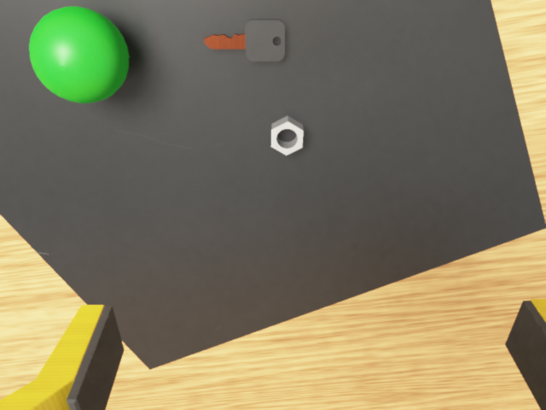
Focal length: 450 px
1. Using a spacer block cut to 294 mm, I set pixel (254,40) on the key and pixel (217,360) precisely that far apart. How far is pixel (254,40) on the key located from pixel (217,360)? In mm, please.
294 mm
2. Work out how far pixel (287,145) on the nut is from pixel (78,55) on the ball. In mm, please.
137 mm
